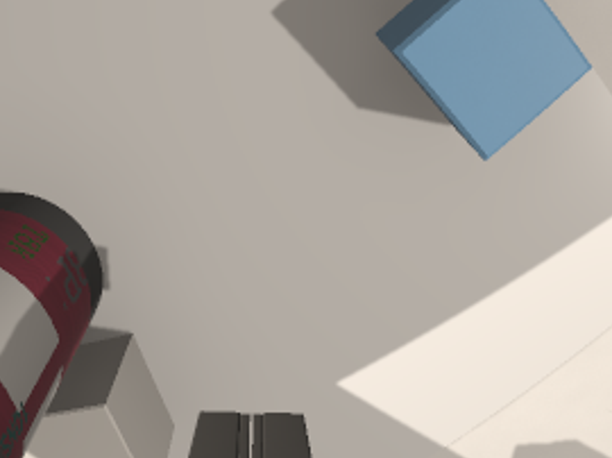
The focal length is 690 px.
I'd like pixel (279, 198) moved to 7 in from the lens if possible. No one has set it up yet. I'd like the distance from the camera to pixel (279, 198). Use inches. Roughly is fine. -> Roughly 8 in
